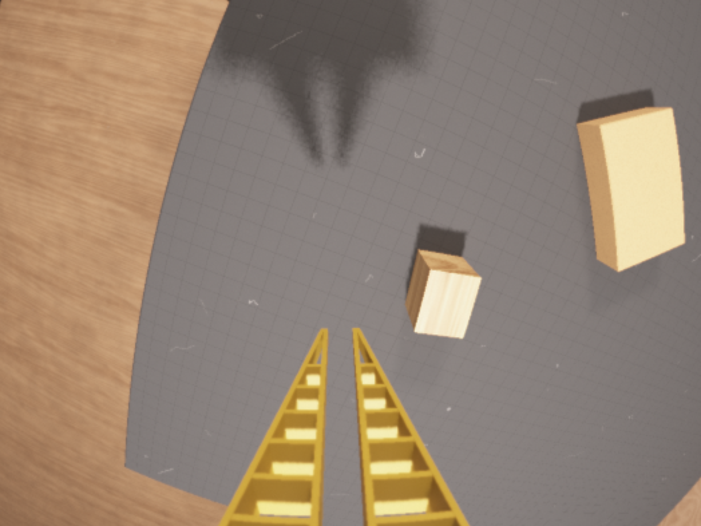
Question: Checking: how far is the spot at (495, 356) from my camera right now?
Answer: about 28.9cm

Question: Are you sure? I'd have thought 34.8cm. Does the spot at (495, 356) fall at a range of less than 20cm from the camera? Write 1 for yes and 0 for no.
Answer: 0

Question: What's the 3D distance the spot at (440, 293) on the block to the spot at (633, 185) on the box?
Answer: about 15.2cm

